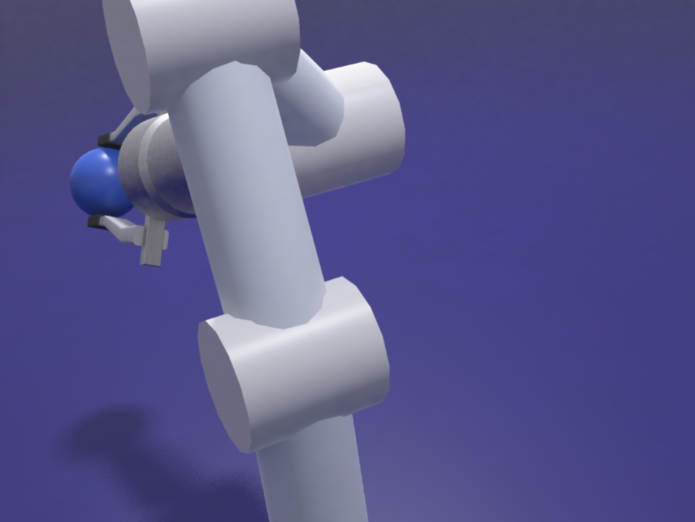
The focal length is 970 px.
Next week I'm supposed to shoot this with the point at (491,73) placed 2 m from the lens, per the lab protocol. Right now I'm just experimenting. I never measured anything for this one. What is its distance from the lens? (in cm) ~158.2 cm
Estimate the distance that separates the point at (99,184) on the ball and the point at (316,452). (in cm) ~34.1 cm
